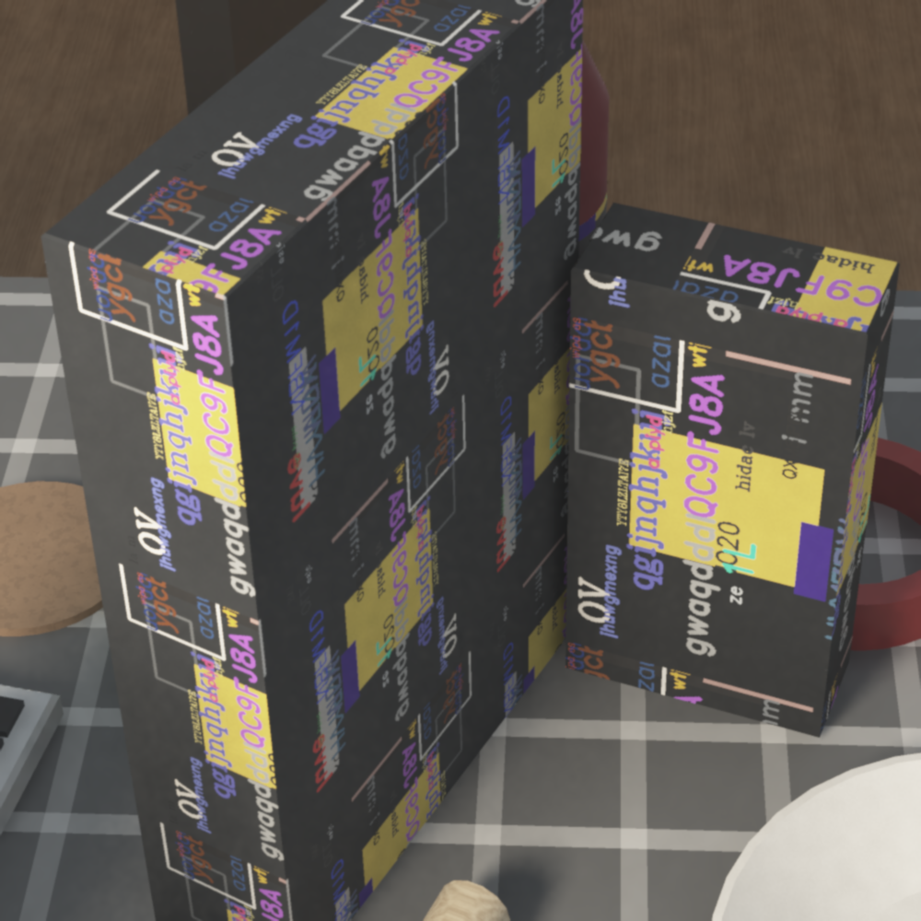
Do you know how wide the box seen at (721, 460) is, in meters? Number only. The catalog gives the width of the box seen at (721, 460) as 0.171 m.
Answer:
0.171
